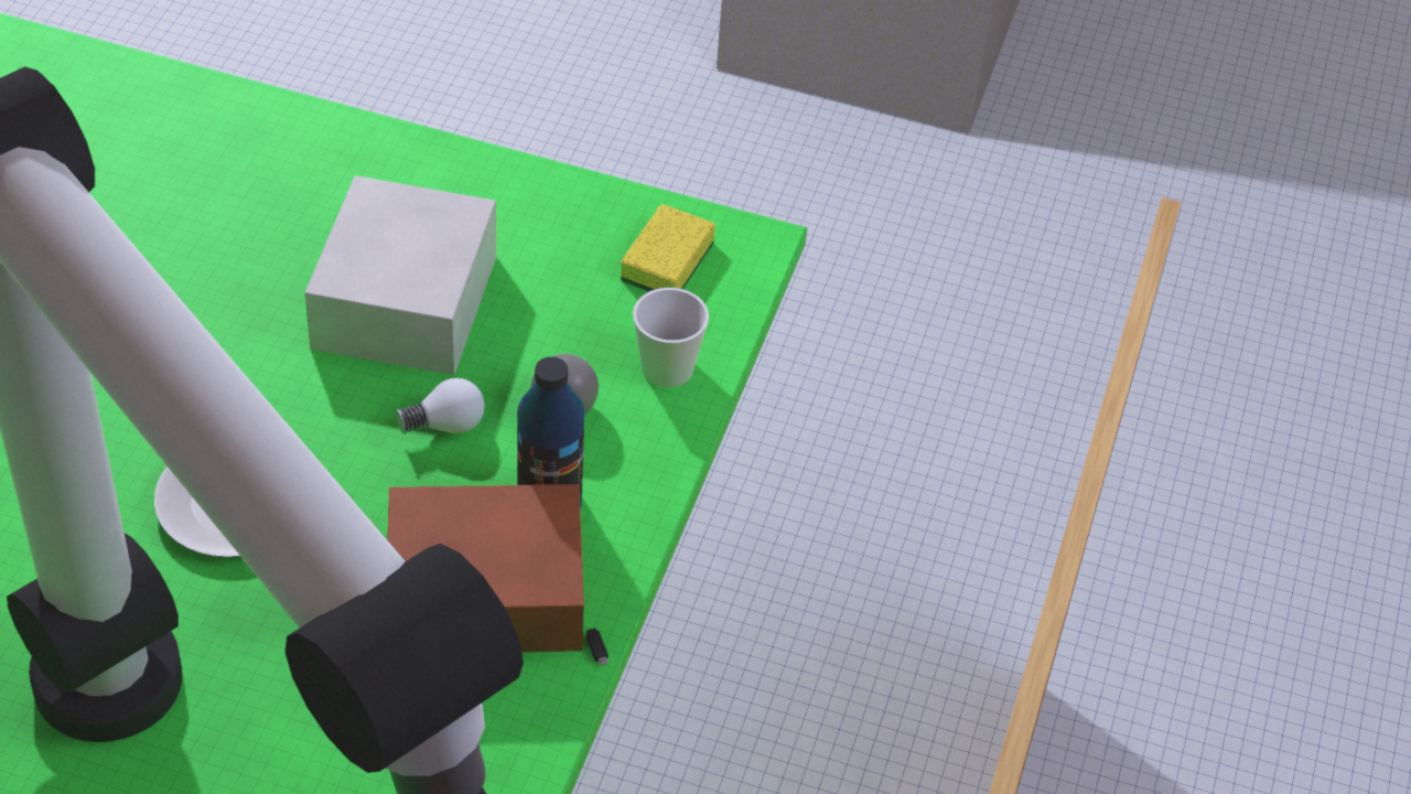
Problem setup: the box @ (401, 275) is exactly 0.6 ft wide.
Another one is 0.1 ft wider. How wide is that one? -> 0.7 ft
